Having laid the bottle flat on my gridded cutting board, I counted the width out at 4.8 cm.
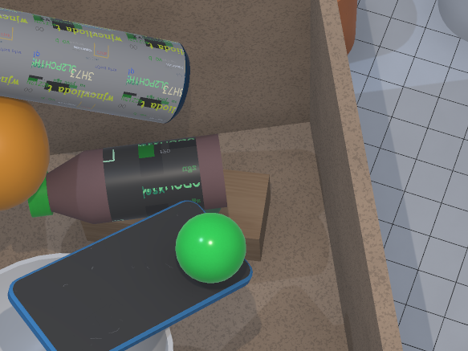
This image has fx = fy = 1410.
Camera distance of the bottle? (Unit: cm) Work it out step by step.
Real size = 4.8 cm (as stated)
Edges: (120, 146), (129, 219)
Apparent size = √((129 - 120)² + (219 - 146)²) = 74 px
Distance = focal length · real size / apparent size = 1410 · 4.8 / 74 = 91.5 cm
